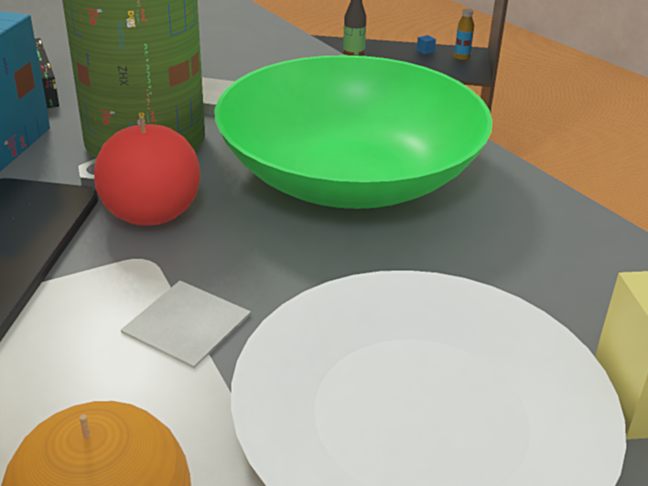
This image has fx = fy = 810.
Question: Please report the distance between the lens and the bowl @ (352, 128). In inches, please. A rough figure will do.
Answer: 24 inches

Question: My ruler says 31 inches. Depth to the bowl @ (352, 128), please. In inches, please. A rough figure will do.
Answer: 31 inches

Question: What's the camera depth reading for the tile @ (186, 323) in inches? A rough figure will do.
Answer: 22 inches

